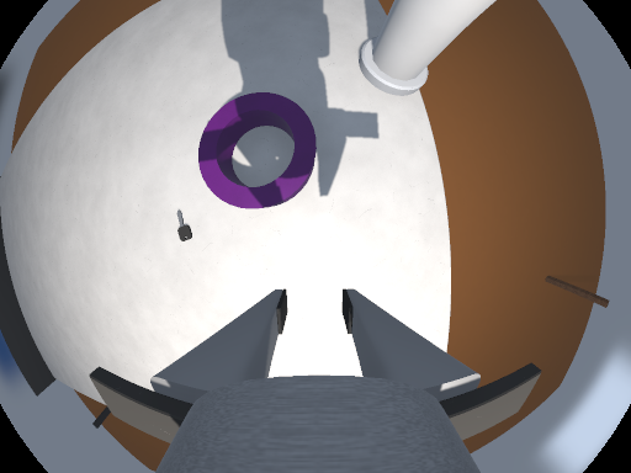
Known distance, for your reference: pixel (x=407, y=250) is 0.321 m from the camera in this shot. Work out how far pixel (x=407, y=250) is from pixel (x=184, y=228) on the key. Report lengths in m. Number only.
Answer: 0.345
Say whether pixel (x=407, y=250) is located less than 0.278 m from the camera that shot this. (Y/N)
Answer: N
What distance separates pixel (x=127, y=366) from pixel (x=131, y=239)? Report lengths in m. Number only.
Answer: 0.361
